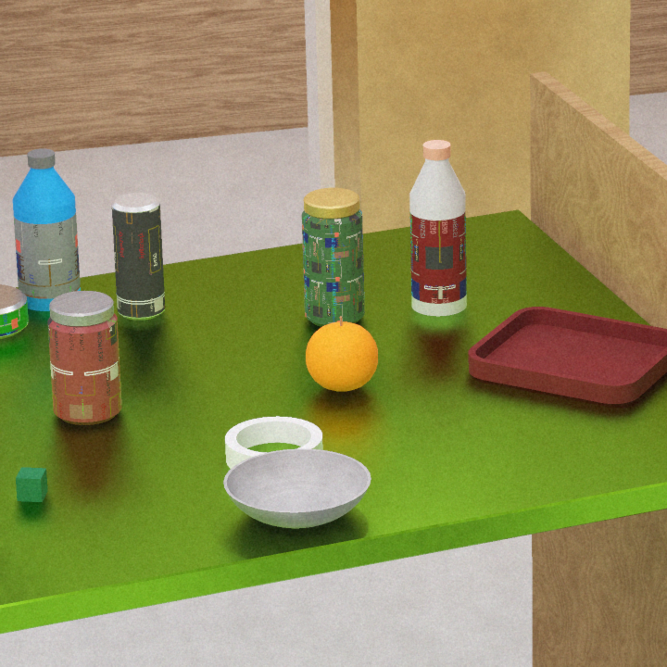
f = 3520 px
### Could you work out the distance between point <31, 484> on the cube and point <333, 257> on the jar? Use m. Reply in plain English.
Straight-line distance, point <31, 484> on the cube to point <333, 257> on the jar: 0.51 metres.

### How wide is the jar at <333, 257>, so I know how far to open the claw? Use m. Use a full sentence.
The physical width of the jar at <333, 257> comes out to 0.06 metres.

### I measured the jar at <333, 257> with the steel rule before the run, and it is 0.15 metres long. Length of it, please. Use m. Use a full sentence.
Along its longest axis, the jar at <333, 257> measures 0.15 metres.

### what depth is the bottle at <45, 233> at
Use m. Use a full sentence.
The depth of the bottle at <45, 233> is 3.99 metres.

